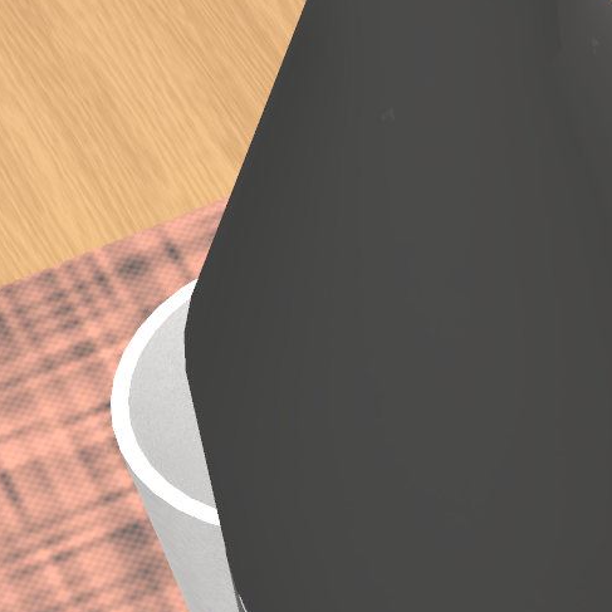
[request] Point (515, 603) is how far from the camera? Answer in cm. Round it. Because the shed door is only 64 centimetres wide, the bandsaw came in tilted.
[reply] About 34 centimetres from the camera.
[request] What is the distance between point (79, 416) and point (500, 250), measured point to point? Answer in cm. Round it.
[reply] roughly 30 centimetres
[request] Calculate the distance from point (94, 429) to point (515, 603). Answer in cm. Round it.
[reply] I get 28 centimetres.
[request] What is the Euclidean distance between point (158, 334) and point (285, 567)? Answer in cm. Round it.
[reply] Close to 15 centimetres.
